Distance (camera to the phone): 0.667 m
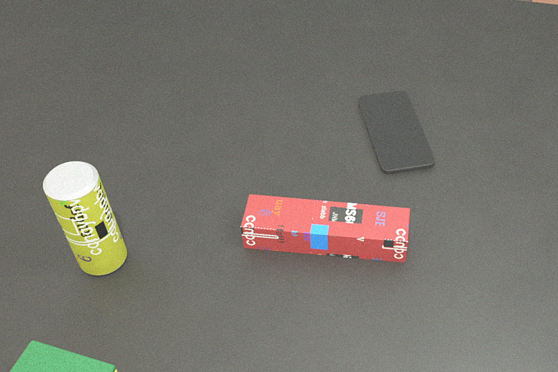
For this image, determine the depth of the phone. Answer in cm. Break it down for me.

Distance from the camera = 66.7 cm (from the question)
Answer: 66.7 cm
